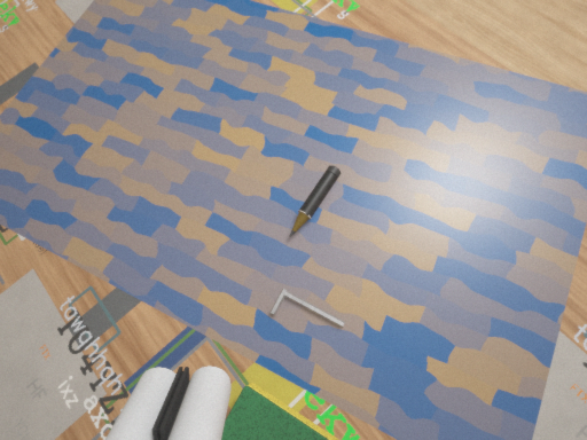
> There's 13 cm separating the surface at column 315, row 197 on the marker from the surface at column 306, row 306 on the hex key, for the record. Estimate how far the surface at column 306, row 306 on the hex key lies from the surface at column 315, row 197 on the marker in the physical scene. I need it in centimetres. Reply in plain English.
Straight line: 13 cm.
